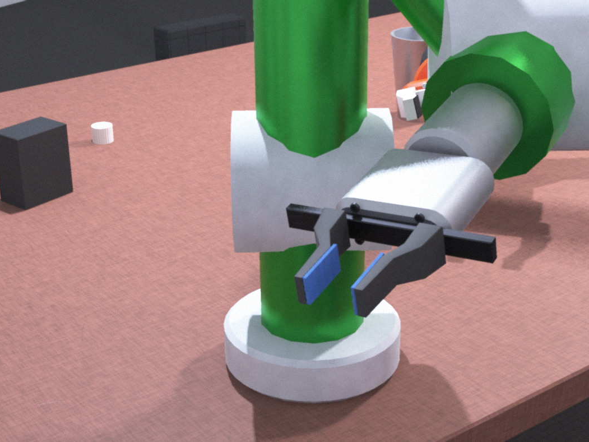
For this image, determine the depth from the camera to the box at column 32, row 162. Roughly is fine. approx. 1.08 meters
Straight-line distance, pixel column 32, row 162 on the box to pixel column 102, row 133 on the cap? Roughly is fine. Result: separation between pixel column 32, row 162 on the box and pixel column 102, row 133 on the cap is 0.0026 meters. About 0.19 meters, going by the photo. Is 0.0026 meters a typo?
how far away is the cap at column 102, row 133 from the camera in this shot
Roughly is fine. approx. 1.26 meters
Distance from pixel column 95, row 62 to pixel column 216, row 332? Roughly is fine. approx. 3.31 meters
